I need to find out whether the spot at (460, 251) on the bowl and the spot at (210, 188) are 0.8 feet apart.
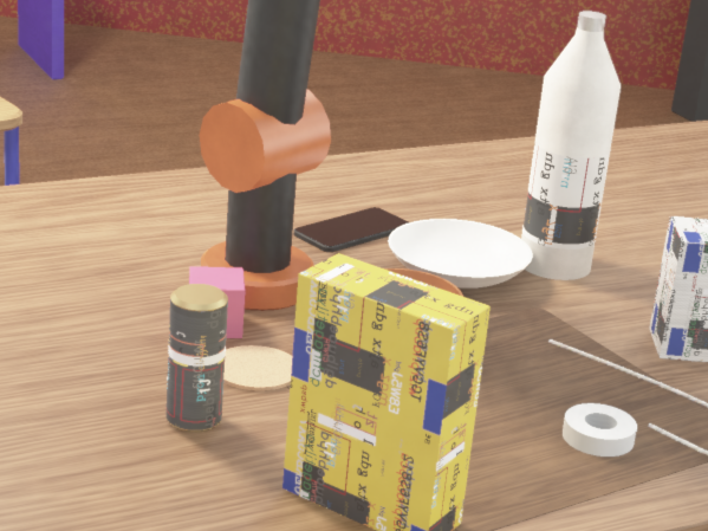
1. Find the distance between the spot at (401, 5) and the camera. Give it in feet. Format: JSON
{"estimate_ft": 16.6}
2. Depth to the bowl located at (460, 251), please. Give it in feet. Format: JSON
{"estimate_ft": 6.2}
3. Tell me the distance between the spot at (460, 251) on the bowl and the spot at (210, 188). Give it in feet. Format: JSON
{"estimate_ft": 1.2}
